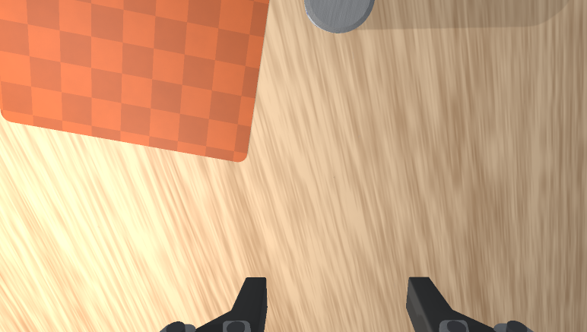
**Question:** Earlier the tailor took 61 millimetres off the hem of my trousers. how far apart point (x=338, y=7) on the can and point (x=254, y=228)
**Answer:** about 306 millimetres

